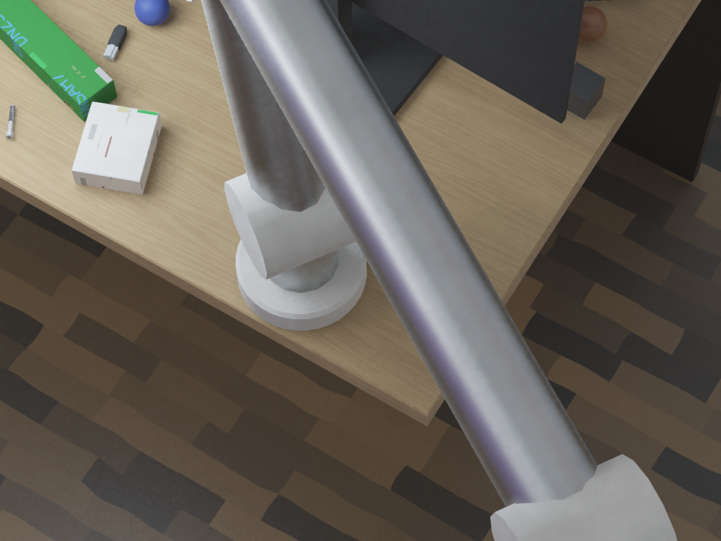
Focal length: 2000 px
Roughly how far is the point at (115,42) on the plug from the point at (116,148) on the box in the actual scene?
Around 0.15m, point to point.

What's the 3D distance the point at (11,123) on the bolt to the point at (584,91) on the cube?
Roughly 0.62m in a straight line.

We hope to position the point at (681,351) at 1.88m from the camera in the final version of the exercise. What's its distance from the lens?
Close to 2.8m.

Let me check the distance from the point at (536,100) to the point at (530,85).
roughly 0.02m

